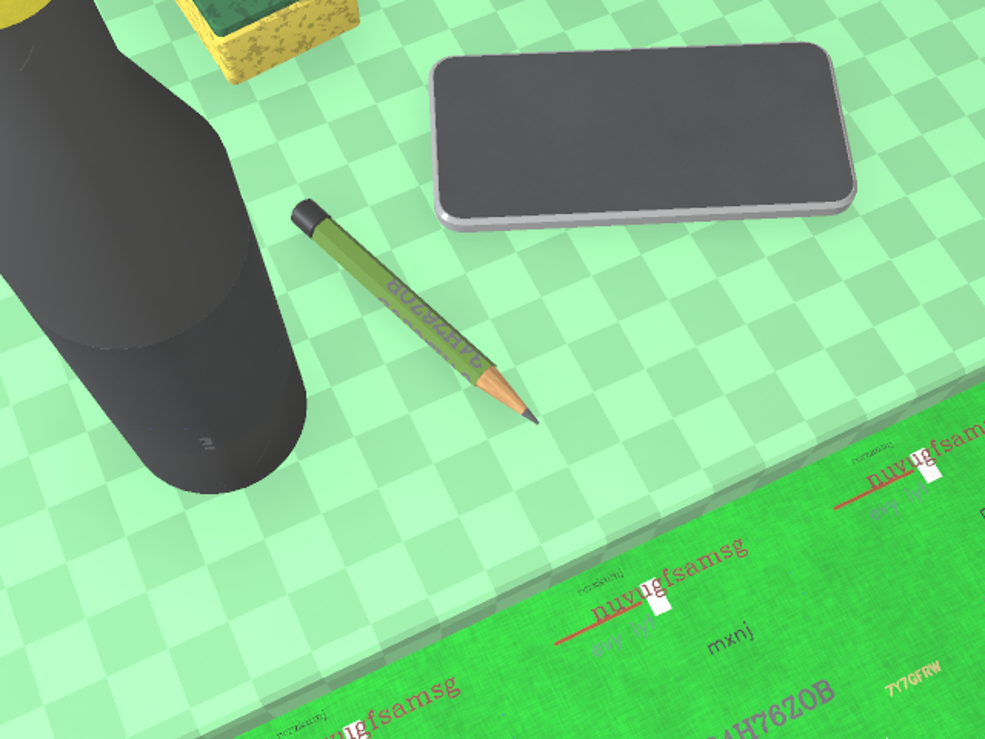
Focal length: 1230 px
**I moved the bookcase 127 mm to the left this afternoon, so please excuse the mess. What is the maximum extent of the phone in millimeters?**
roughly 153 mm

